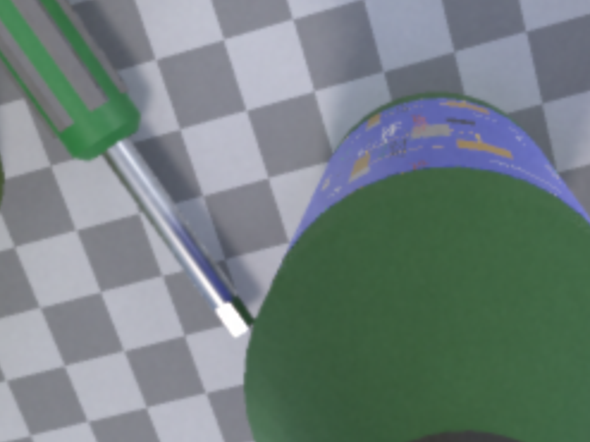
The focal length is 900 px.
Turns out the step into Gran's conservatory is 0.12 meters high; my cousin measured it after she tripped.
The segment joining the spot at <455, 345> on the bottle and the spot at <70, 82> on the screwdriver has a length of 0.157 meters.
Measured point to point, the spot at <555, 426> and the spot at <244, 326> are 0.157 meters apart.
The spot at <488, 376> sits 0.11 meters from the camera.
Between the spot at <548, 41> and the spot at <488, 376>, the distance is 0.156 meters.
